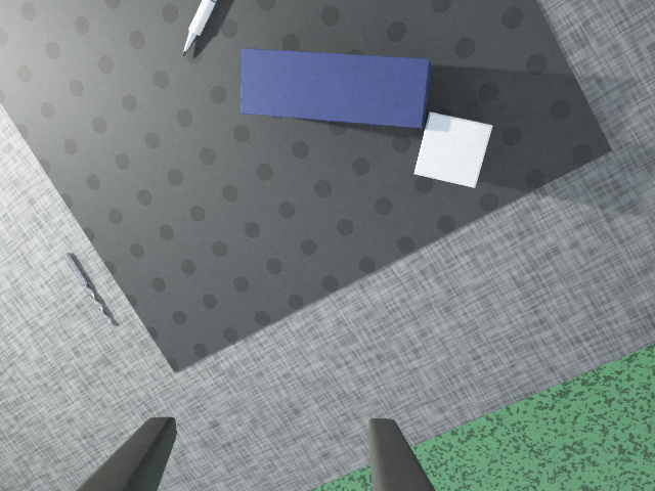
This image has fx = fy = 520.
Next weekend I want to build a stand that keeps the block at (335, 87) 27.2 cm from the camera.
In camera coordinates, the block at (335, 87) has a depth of 31.6 cm.
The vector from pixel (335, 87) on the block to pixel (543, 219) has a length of 16.5 cm.
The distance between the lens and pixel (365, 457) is 42.8 cm.
